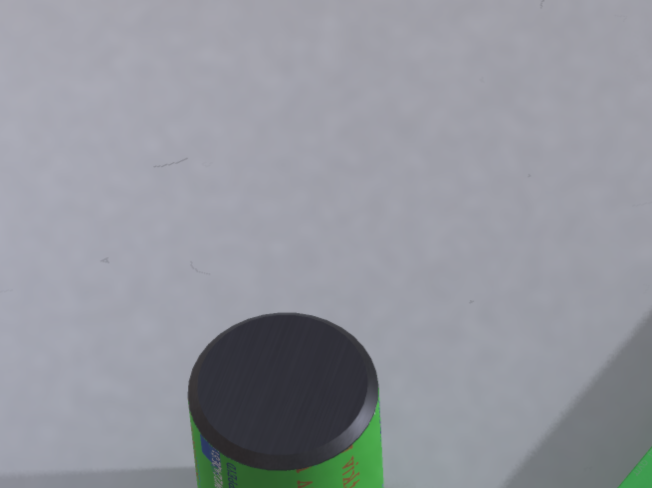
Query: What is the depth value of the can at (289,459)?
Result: 5.6 ft.
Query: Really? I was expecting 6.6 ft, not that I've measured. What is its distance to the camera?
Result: 5.6 ft.
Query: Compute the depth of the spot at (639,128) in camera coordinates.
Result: 6.3 ft.
